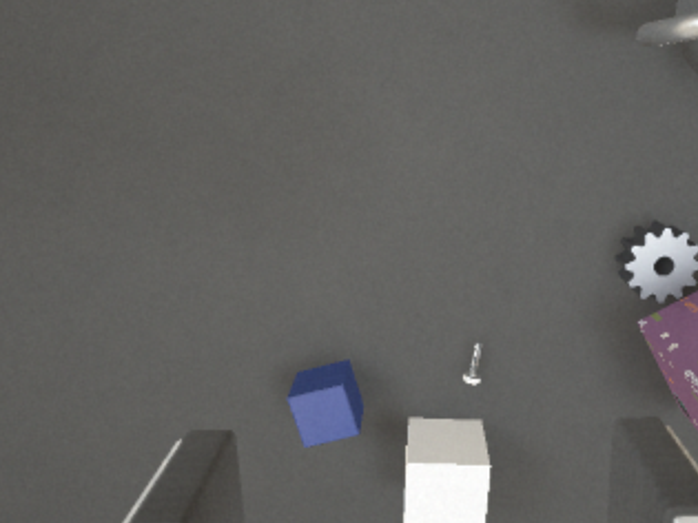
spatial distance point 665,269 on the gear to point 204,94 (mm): 260
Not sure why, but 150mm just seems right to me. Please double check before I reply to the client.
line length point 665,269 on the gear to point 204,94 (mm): 260
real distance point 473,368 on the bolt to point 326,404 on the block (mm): 84
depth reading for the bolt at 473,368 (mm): 339
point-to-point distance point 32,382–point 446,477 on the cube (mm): 242
